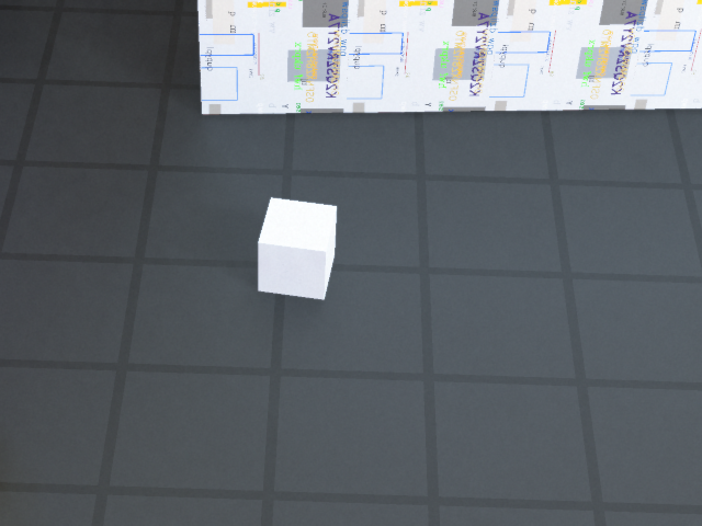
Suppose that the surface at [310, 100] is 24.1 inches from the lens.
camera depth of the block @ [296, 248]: 20.7 inches.
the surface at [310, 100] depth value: 24.1 inches.
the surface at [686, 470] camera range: 19.4 inches.
